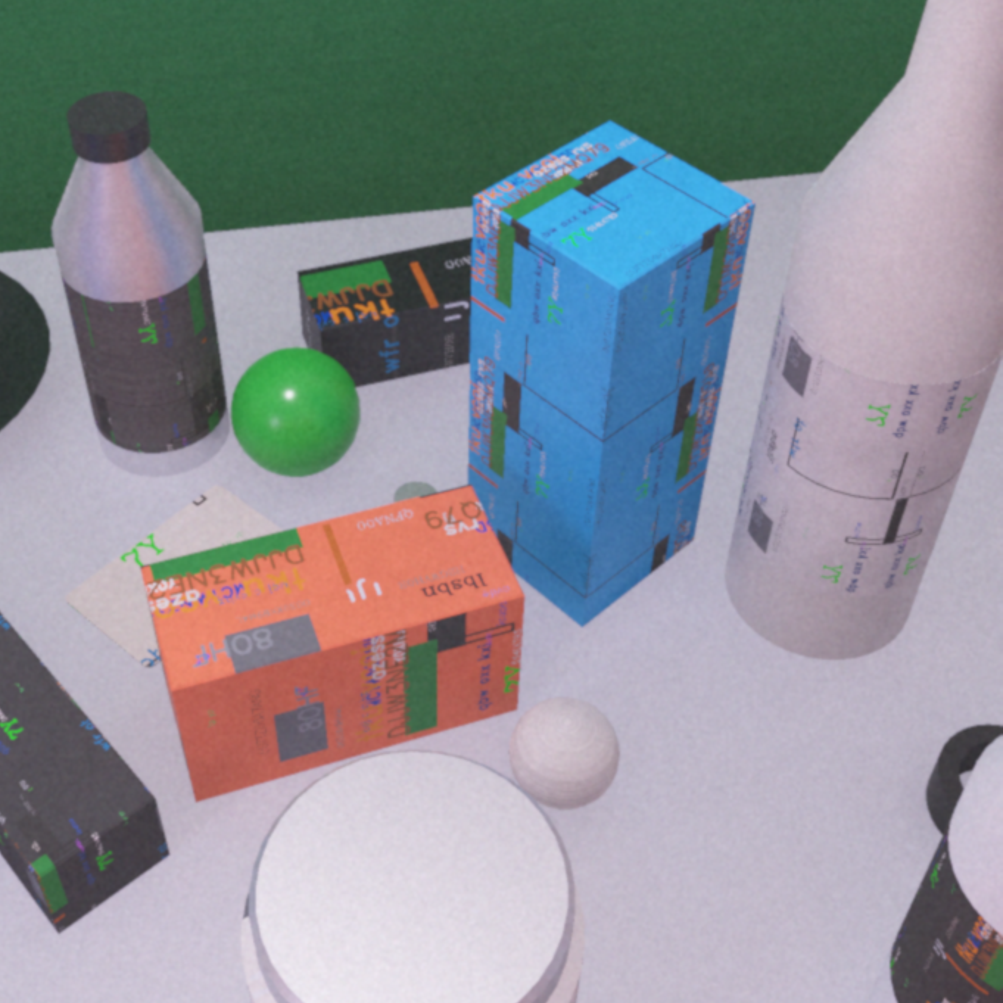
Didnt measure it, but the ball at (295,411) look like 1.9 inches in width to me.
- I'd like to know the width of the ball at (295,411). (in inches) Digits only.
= 2.2
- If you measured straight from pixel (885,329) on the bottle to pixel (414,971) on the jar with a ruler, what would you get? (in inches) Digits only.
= 9.8
